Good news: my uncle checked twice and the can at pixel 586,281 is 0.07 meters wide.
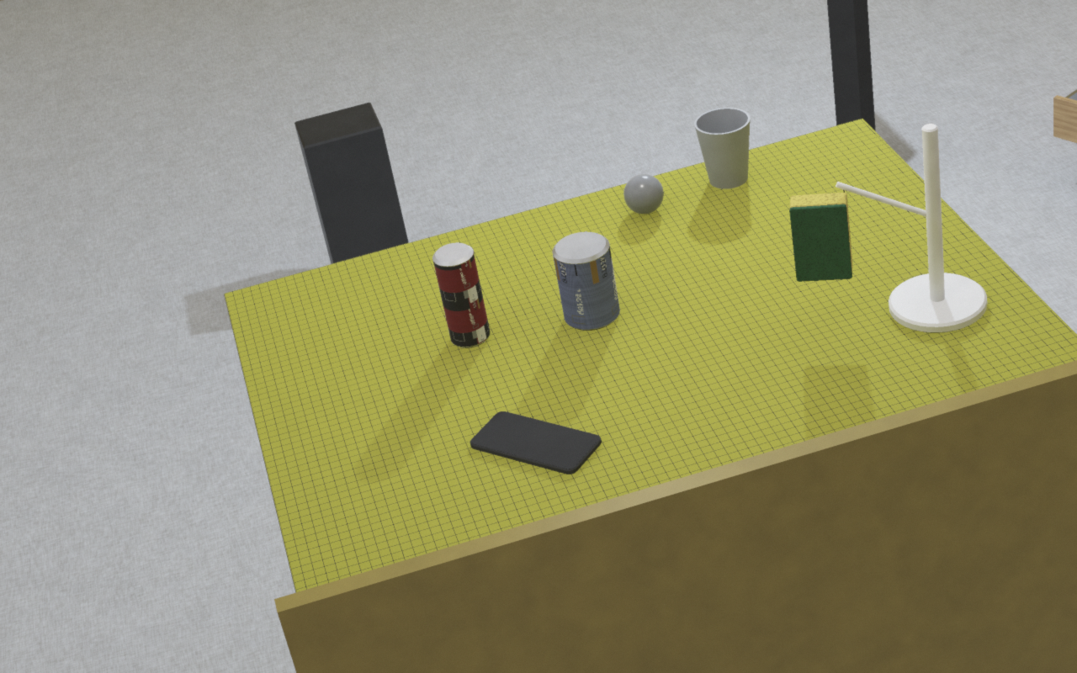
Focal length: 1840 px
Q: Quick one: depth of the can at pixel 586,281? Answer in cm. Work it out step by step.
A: Actual size ≈ 7.0 cm (as stated)
Endpoints: (558, 285), (614, 276)
Size in the image = √((614 - 558)² + (285 - 276)²) = 57 px
Depth = focal length × actual size / size in the image = 1840 × 7.0 / 57 = 226.0 cm
